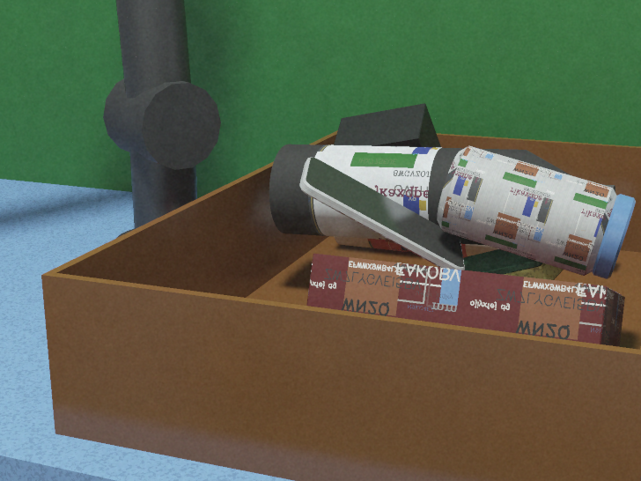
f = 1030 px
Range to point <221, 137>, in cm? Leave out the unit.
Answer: 135.8
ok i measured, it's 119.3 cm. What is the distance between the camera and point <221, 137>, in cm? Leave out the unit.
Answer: 119.3
